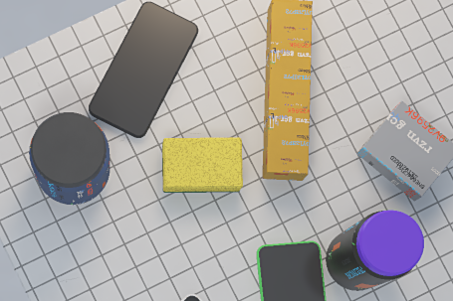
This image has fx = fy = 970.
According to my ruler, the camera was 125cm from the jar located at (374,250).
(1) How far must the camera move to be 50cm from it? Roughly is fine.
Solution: 75cm
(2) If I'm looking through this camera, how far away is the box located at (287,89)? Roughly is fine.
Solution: 142cm
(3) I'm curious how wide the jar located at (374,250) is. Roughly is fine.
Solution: 9cm
